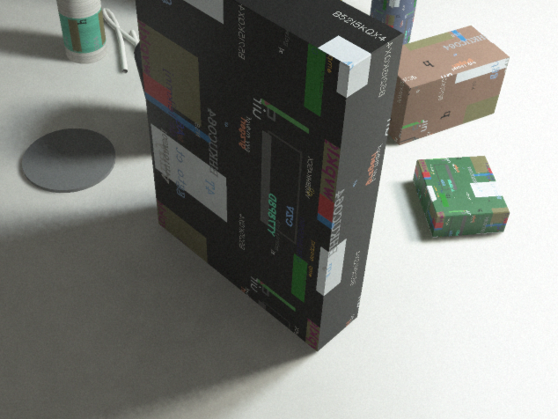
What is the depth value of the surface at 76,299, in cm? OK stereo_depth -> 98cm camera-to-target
98cm.

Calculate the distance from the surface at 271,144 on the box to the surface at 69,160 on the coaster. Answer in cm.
Approx. 44.9cm.

